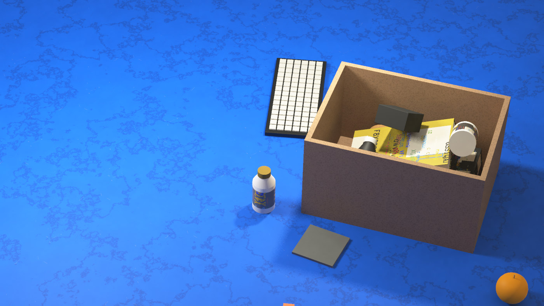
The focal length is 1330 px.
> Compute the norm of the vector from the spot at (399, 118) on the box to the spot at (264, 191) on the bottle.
Approximately 0.34 meters.
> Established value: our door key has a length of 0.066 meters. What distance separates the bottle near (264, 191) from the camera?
The bottle near (264, 191) sits about 3 meters away.
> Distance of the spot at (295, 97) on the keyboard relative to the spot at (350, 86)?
Roughly 0.23 meters in a straight line.
